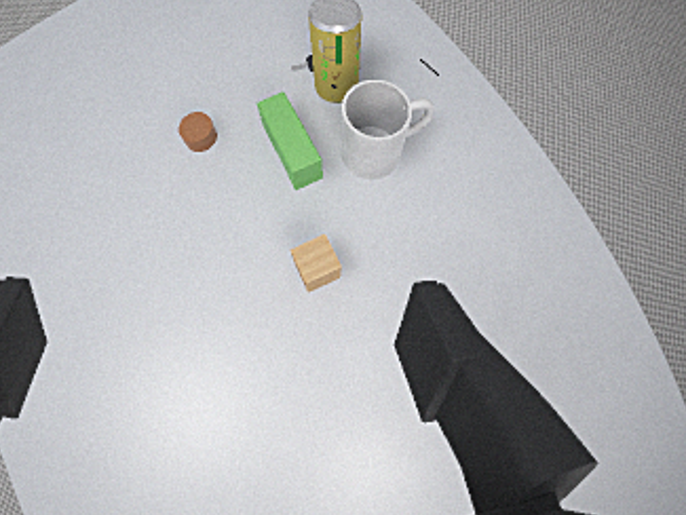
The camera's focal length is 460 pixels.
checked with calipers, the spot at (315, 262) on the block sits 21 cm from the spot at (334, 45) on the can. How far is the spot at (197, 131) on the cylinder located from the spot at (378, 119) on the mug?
about 21 cm
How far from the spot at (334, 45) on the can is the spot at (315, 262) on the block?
21 cm
